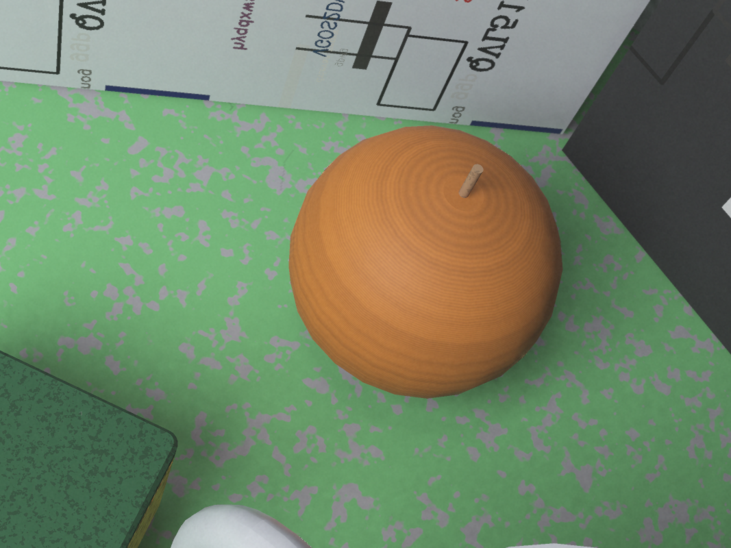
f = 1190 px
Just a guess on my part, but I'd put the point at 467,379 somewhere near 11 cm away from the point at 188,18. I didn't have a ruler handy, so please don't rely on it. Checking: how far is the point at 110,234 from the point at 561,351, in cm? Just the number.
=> 13
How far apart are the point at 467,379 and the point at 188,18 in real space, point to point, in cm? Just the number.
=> 12.3
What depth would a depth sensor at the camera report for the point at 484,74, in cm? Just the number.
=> 35.1
